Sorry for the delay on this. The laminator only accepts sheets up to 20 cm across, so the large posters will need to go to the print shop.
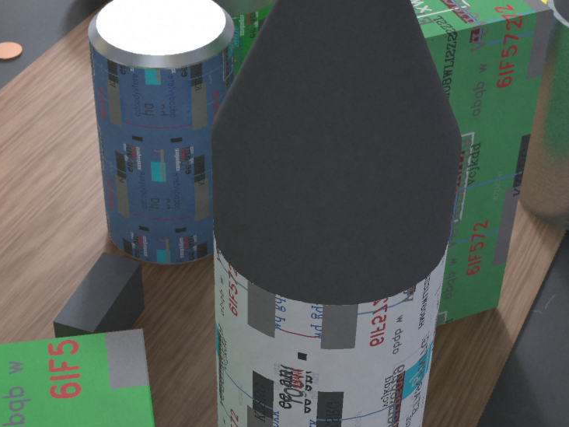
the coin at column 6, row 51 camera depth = 73.9 cm
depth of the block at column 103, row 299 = 52.5 cm
